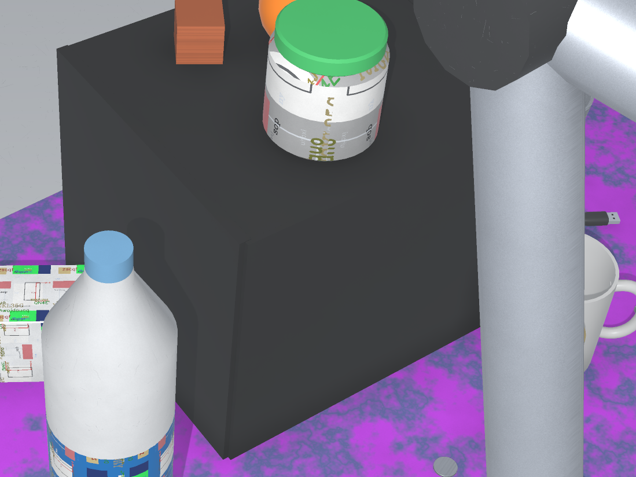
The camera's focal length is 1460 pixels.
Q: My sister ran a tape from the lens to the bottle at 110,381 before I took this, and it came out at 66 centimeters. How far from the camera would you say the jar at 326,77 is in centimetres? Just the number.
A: 73
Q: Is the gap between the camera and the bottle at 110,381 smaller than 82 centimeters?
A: Yes
